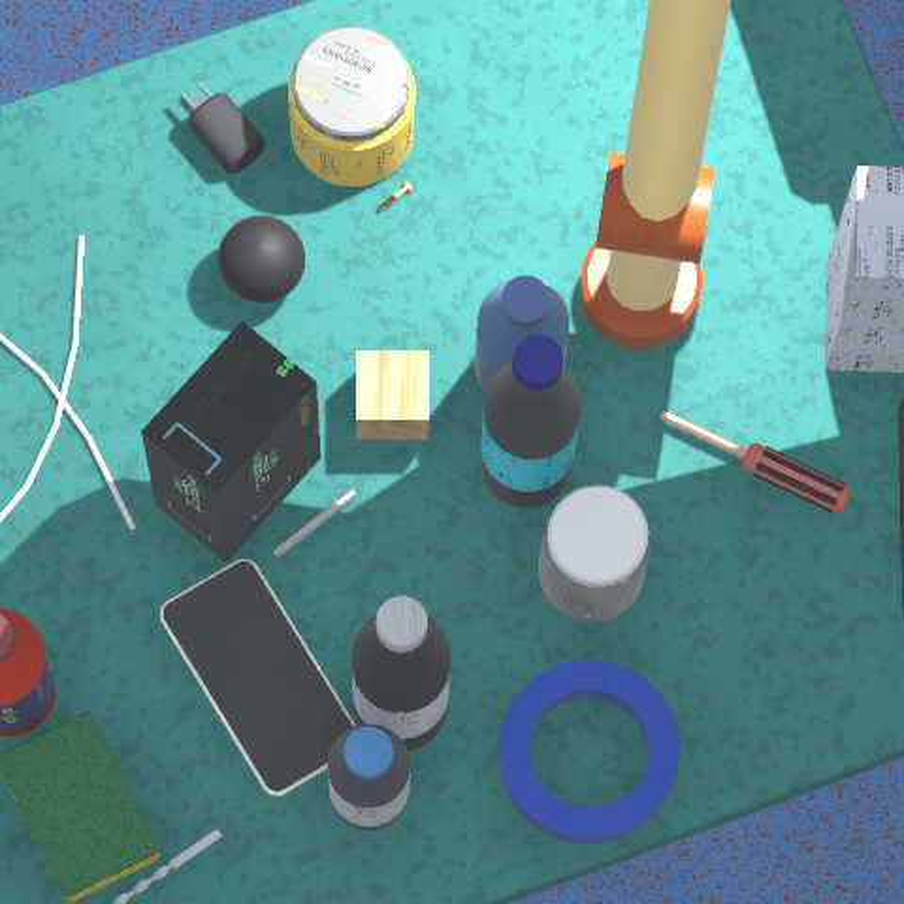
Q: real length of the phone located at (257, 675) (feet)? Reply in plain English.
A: The span of the phone located at (257, 675) along its longest direction is 0.5 feet.
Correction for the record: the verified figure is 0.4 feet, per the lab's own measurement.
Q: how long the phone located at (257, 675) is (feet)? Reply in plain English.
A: The true length of the phone located at (257, 675), not its pixel size, is 0.4 feet.
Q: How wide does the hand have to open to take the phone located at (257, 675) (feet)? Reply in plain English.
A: The phone located at (257, 675) measures 0.2 feet across.
